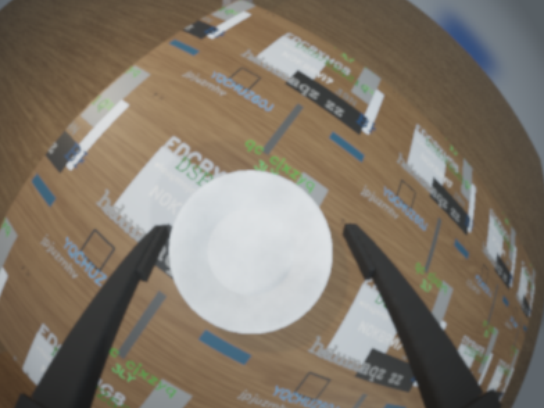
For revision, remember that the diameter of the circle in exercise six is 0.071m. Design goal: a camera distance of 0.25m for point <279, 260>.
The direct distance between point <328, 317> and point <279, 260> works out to 0.081m.
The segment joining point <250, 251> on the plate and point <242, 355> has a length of 0.103m.
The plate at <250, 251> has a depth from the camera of 0.211m.
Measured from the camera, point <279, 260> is 0.216m away.
